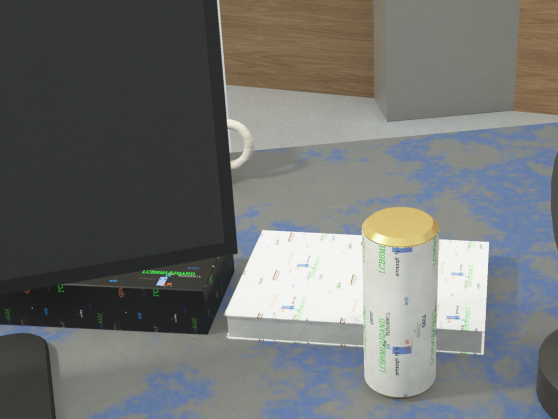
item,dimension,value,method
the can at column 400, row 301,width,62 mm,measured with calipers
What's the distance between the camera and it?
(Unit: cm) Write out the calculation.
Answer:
True span ≈ 6.2 cm (given)
Opposite edges: (363, 303), (437, 303)
Span in the image = 437 - 363 = 74 px
Focal length ≈ 1010 px
Distance from the camera = focal length · true span / span in the image = 1010 · 6.2 / 74 = 84.6 cm
